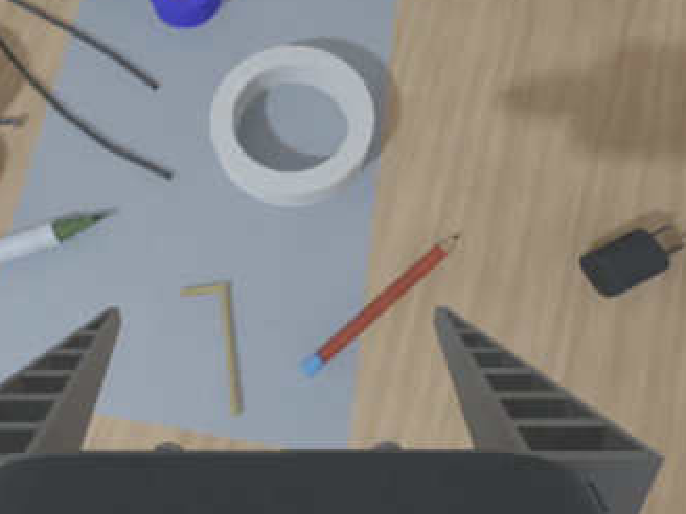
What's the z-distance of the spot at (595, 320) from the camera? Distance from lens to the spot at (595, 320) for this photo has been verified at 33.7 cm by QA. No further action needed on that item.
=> 33.7 cm
